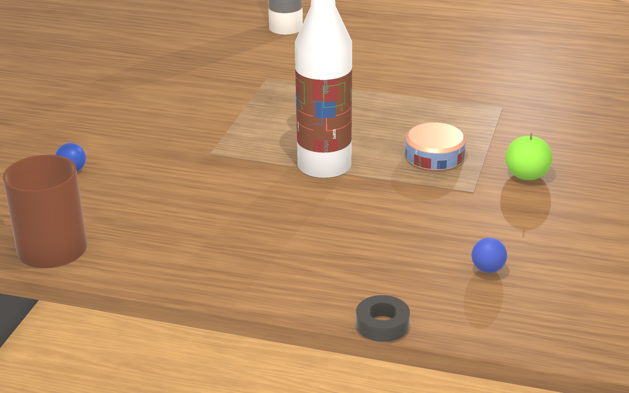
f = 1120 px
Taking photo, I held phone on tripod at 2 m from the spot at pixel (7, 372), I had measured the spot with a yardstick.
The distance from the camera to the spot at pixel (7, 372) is 2 m.
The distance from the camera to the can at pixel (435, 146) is 1.29 m.
